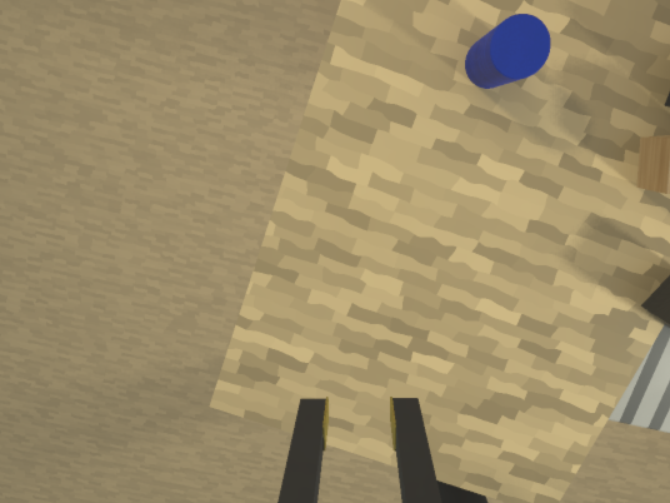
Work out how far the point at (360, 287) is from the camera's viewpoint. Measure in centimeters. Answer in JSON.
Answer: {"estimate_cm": 29.8}
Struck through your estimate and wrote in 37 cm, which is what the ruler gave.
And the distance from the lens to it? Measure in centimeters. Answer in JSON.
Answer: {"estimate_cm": 37}
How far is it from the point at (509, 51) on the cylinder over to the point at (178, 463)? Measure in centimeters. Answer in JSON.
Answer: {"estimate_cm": 187.7}
